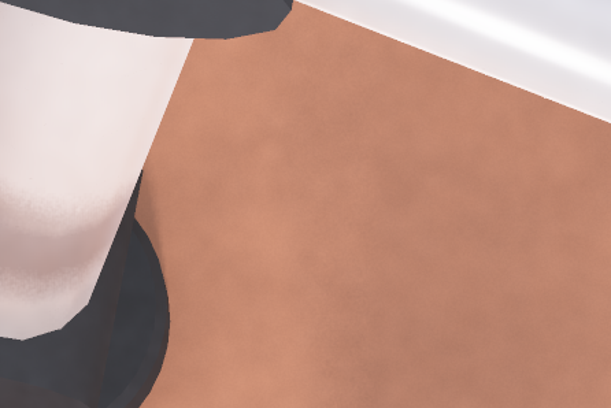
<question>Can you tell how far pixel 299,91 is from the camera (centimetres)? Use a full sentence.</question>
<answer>The z-distance from the camera to pixel 299,91 is 161 cm.</answer>
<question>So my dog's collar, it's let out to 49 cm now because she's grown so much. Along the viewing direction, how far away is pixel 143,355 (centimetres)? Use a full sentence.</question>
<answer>In camera coordinates, pixel 143,355 has a depth of 155.1 cm.</answer>
